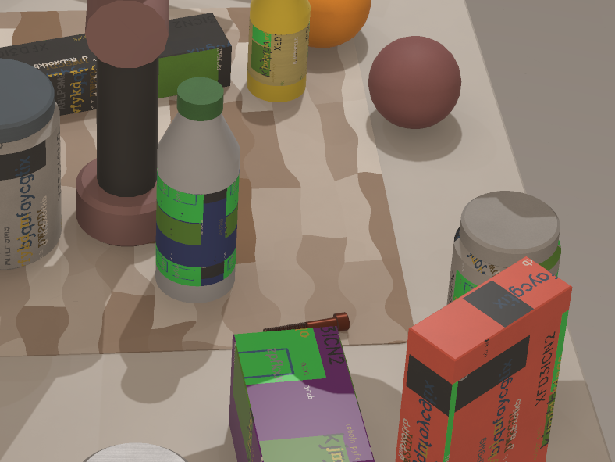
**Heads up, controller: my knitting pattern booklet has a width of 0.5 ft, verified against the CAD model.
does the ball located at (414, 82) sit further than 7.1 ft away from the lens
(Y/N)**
N.

